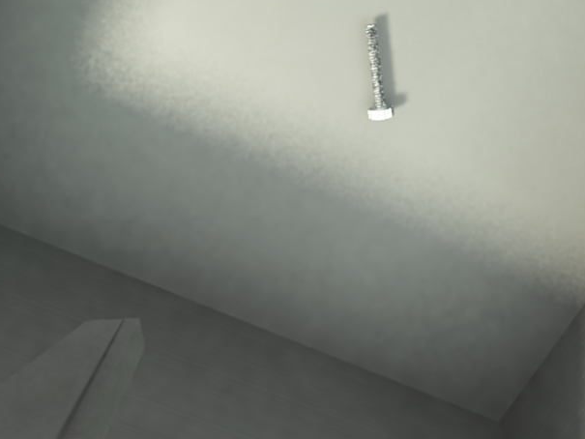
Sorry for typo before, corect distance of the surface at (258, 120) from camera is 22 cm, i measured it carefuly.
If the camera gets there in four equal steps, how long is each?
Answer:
5.5 cm.
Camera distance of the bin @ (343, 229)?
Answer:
23.4 cm.
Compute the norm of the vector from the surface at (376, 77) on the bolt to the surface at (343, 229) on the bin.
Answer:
5.5 cm.
